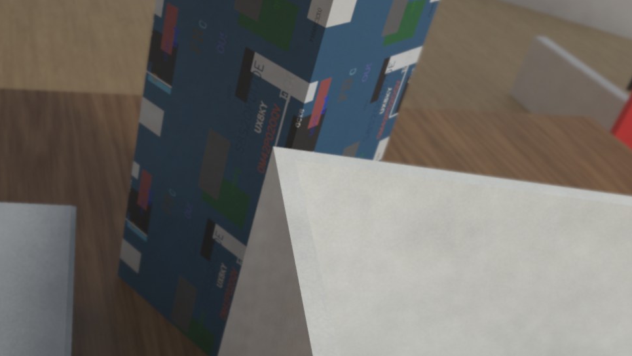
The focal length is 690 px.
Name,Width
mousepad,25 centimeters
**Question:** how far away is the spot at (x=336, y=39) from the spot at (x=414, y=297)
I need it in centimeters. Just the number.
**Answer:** 10

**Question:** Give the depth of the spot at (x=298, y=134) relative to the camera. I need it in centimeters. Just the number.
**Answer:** 22

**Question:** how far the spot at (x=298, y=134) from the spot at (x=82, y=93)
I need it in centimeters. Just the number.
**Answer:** 26

